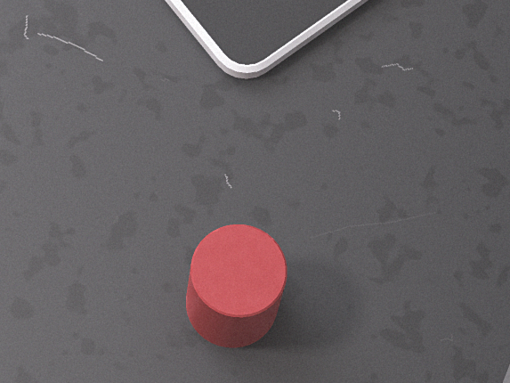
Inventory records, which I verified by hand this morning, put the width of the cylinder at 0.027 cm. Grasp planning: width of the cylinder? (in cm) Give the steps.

0.027 cm can't be right, so I'll go by the picture.
Depth ≈ 65.1 cm
Edges: (189, 276), (281, 295)
Apparent size = √((281 - 189)² + (295 - 276)²) = 94 px
Focal length ≈ 2280 px
Physical size = depth × apparent size / focal length = 65.1 × 94 / 2280 = 2.7 cm
